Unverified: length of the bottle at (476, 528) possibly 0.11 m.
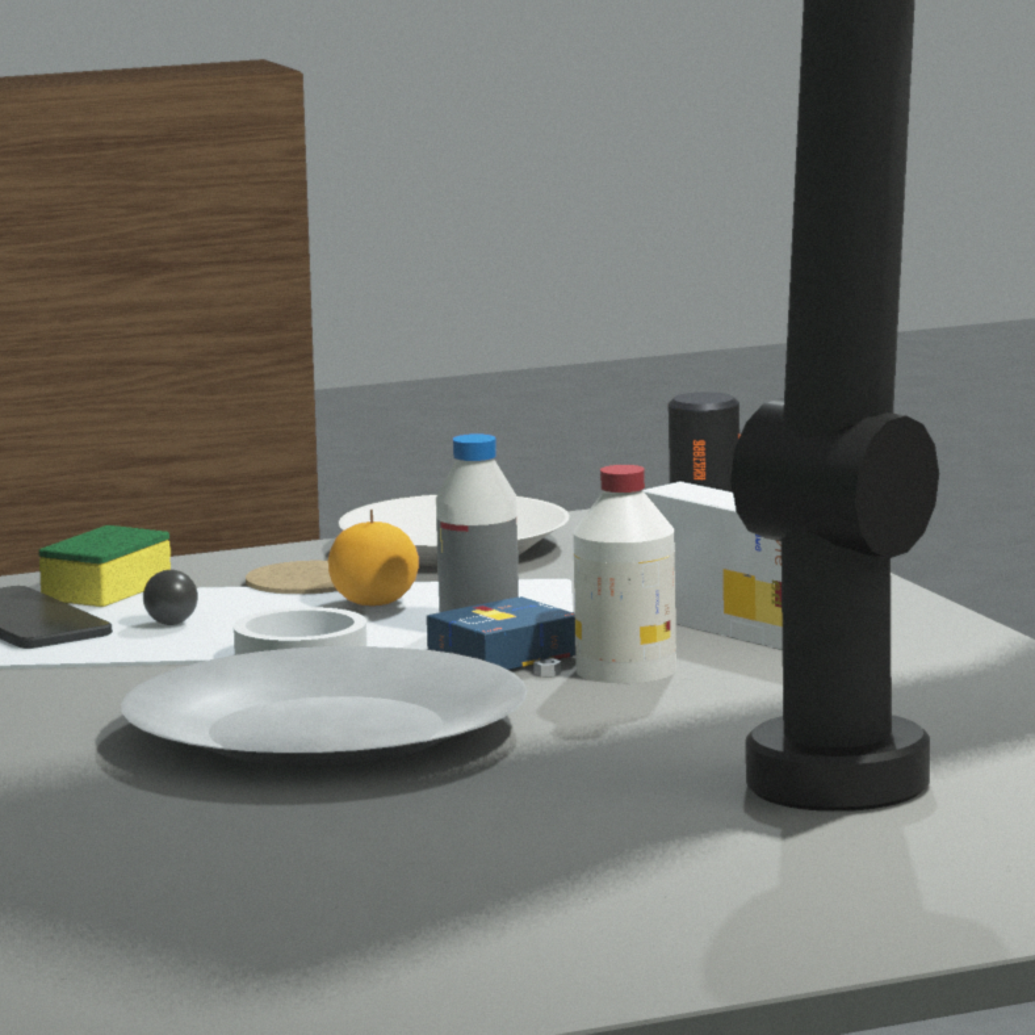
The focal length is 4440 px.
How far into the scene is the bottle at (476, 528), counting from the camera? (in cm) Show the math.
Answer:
Actual size ≈ 11.9 cm
Endpoints: (474, 435), (478, 603)
Apparent size = √((478 - 474)² + (603 - 435)²) = 168 px
Depth = focal length · actual size / apparent size = 4440 · 11.9 / 168 = 314.5 cm
